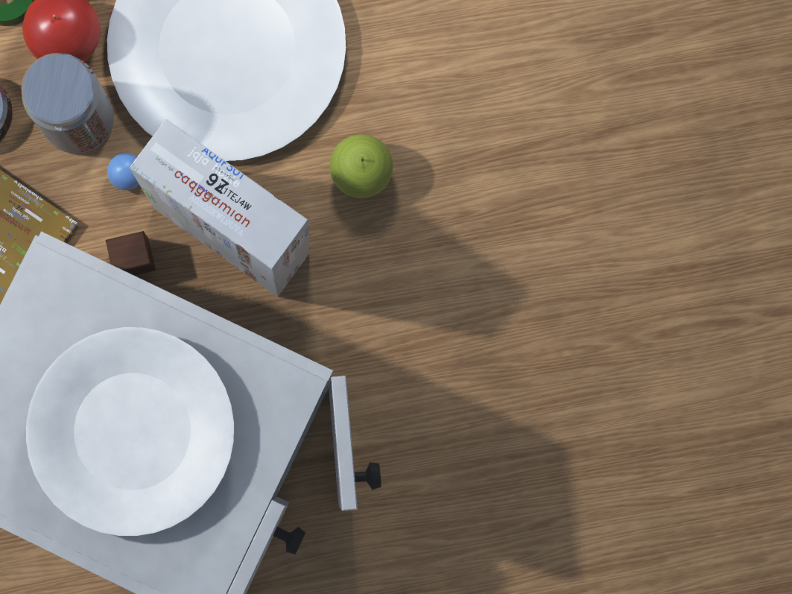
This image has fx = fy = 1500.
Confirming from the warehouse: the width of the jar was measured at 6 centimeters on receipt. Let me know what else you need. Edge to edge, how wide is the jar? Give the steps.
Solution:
Real size ≈ 6.0 cm, as given
No estimate is needed, so the answer is 6.0 cm.
